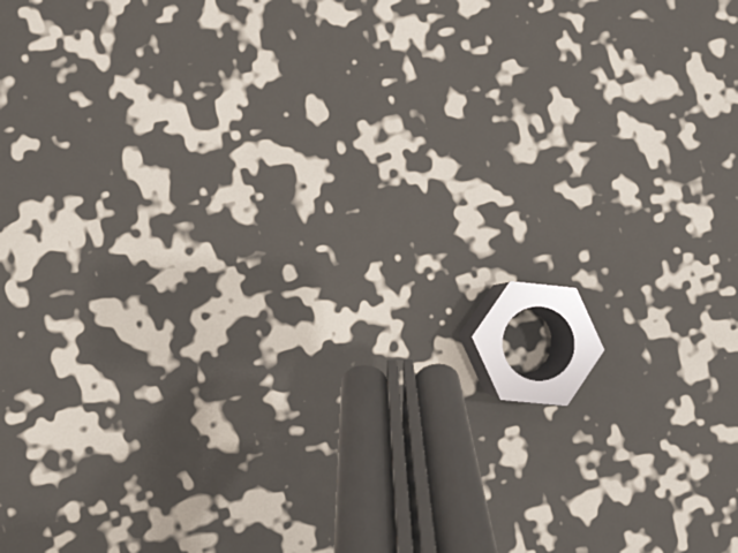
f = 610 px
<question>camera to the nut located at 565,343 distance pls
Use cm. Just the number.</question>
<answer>17.3</answer>
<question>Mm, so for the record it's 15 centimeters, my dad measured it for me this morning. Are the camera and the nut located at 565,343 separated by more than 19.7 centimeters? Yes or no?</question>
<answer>No</answer>
